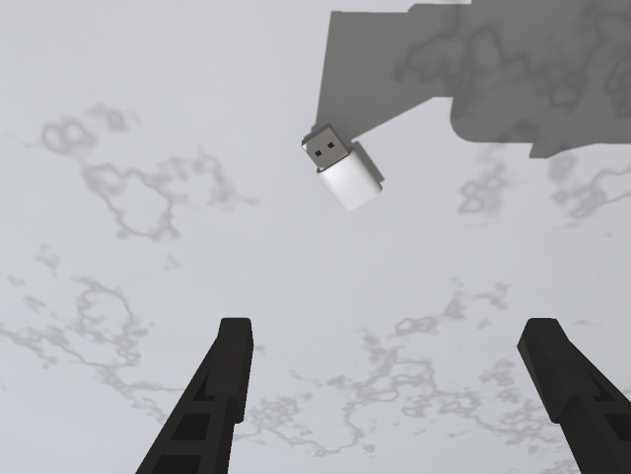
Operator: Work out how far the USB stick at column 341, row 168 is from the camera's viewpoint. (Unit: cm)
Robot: 15.7 centimetres.
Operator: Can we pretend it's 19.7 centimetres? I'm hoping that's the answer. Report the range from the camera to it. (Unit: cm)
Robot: 15.7 centimetres.
